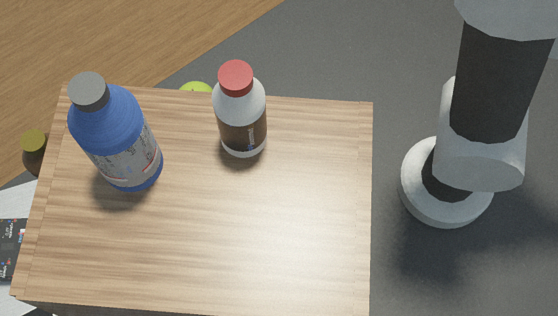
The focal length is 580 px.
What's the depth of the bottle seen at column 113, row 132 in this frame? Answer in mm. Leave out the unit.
478
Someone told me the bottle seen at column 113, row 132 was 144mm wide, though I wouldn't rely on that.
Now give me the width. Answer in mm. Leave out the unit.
60
